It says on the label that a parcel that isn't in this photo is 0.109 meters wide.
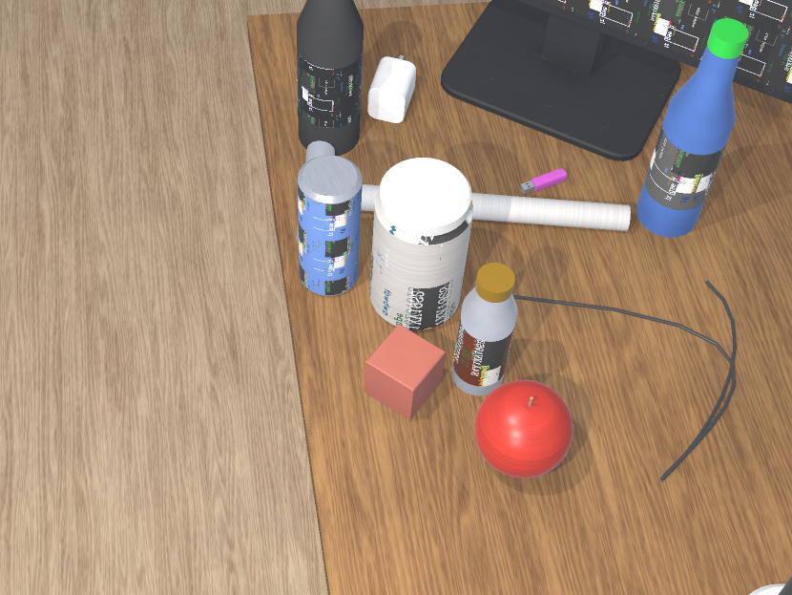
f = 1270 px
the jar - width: 0.078 meters
